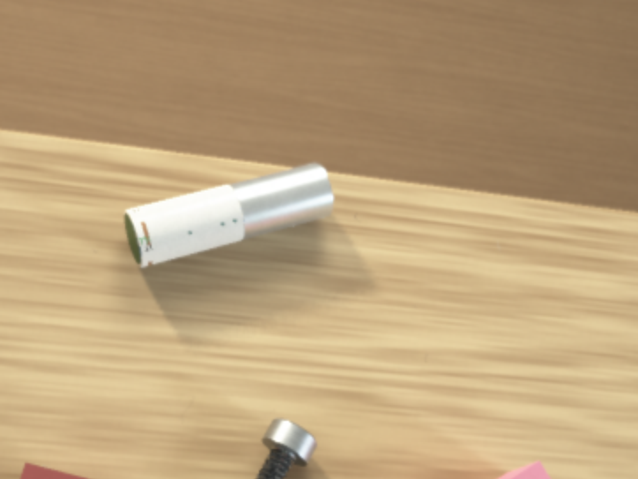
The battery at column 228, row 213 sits 29.9 centimeters from the camera.
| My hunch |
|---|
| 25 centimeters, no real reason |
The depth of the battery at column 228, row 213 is 29.9 centimeters.
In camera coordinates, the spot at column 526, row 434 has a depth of 31.5 centimeters.
